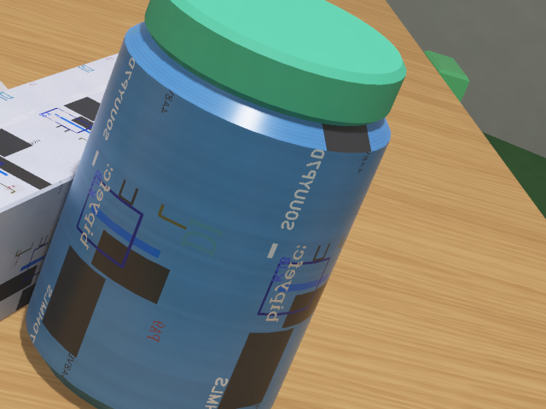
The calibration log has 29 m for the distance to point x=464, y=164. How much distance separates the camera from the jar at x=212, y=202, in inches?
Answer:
~15.3 in.
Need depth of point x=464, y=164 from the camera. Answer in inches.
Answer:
I think there's been a mix-up: it looks like 28.8 in, not 29 m.
